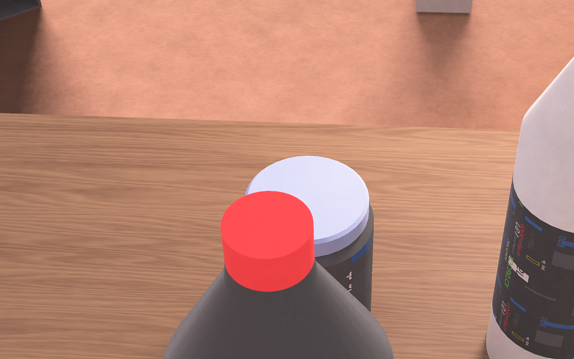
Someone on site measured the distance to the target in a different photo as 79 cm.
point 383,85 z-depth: 213.8 cm
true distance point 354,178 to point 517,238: 11.1 cm
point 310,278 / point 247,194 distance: 29 cm
